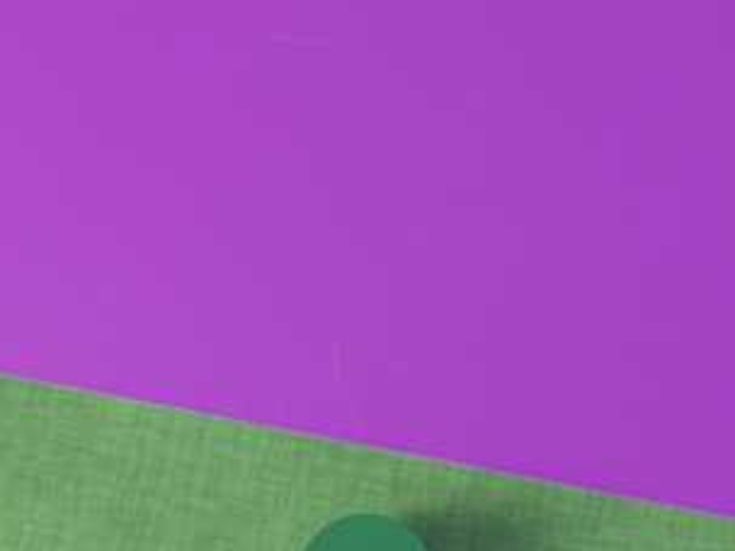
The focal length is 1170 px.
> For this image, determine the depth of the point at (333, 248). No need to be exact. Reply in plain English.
The depth at the point at (333, 248) is 34cm.
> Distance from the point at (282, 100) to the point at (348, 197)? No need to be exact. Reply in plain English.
A string stretched from the point at (348, 197) to the point at (282, 100) would measure 4cm.
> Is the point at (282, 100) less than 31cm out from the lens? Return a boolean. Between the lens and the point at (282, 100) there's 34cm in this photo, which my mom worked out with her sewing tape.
False
